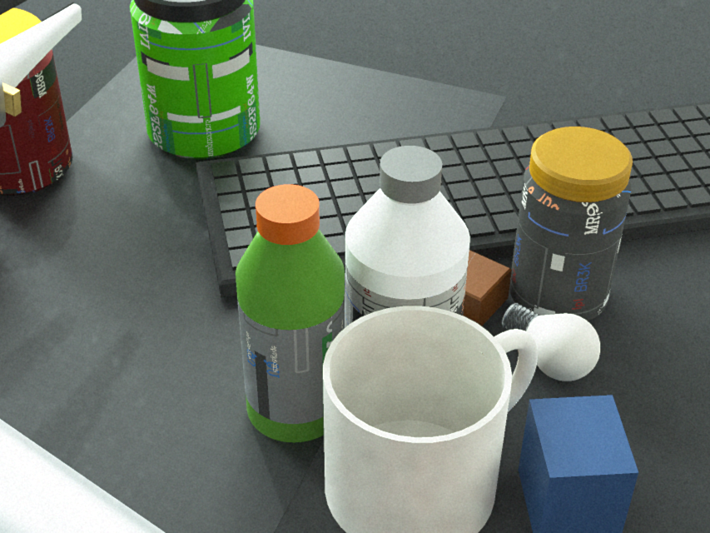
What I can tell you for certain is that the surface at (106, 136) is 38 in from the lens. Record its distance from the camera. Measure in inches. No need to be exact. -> 38 in
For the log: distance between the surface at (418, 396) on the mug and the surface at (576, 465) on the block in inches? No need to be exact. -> About 5 in
